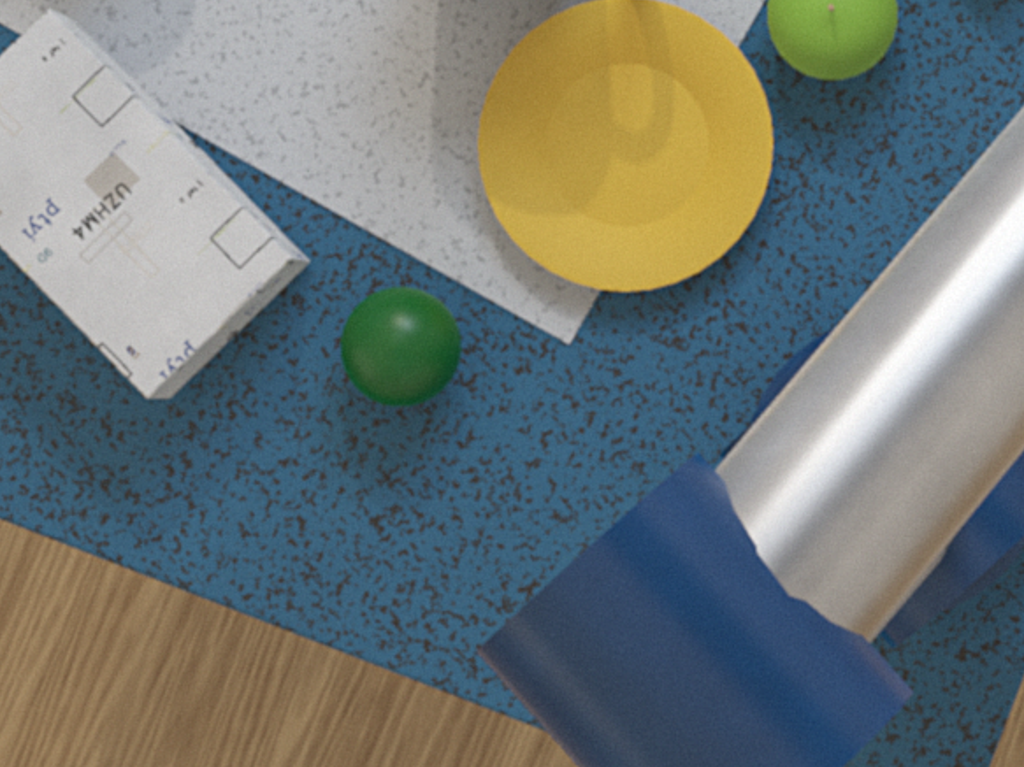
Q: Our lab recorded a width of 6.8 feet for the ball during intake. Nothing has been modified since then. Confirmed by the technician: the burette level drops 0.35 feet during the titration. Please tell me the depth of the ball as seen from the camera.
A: about 6.1 feet
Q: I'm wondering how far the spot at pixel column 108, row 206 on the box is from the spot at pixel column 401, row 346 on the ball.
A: about 0.5 feet
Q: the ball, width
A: It looks closer to 0.2 feet, so I'd double-check that 6.8 feet.
